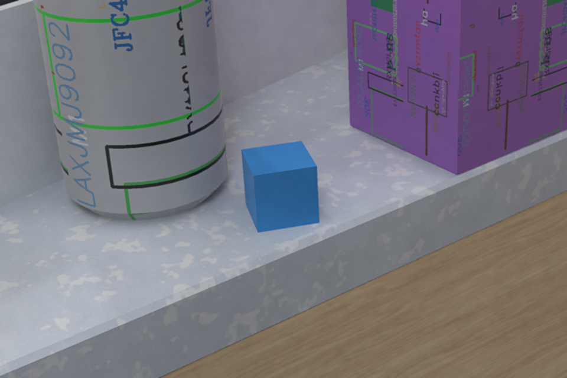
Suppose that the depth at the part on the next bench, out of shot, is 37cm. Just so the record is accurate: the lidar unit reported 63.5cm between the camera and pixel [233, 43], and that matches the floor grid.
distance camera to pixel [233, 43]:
63.5cm
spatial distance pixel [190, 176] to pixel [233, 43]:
15.2cm
